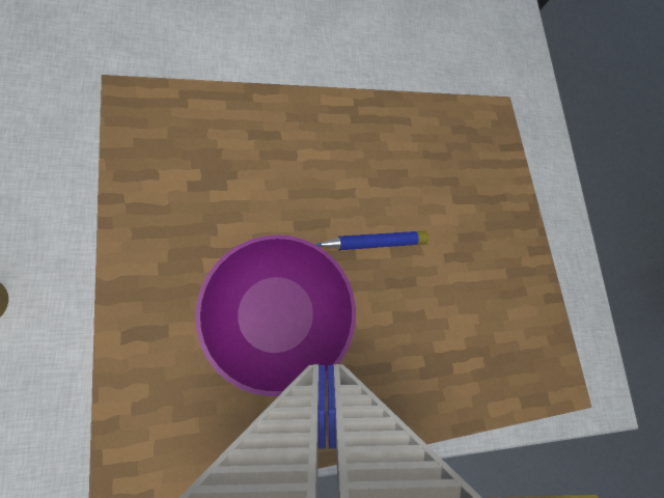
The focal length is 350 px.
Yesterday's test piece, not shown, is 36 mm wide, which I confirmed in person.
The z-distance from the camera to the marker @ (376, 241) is 303 mm.
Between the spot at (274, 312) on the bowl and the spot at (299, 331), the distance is 25 mm.
